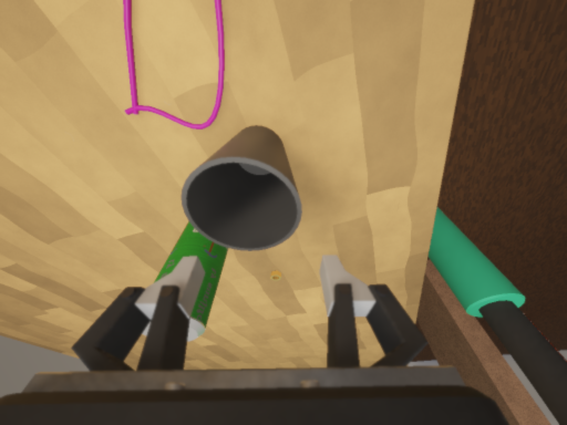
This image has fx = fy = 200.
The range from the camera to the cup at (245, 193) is 0.186m.
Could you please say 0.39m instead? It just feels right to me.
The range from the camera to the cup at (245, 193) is 0.186m.
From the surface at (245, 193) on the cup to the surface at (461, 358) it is 1.862m.
